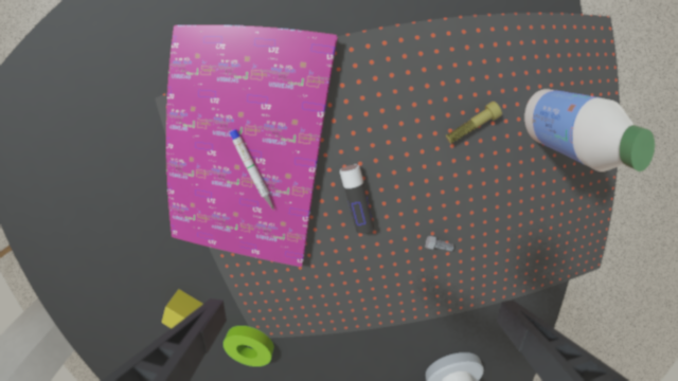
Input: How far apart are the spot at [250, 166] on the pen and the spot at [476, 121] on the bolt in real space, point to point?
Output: 20.9 cm
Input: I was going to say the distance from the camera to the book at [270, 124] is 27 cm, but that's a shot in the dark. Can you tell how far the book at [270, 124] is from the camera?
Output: 26.1 cm
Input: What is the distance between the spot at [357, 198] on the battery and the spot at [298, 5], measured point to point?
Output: 18.5 cm
